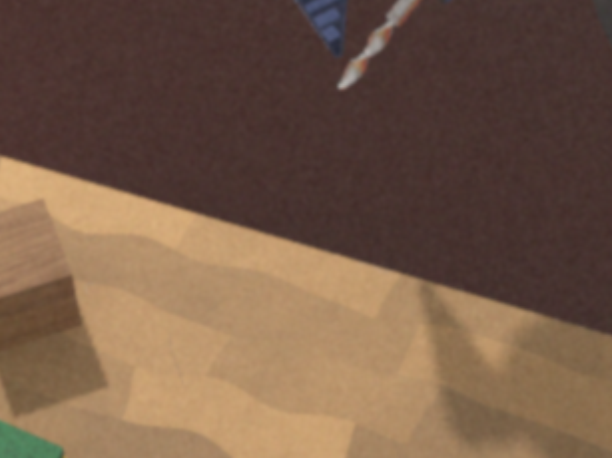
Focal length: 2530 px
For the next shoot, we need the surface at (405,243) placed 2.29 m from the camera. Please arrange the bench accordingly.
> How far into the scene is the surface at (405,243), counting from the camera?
About 1.74 m.
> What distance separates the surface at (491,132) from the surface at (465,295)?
About 0.34 m.
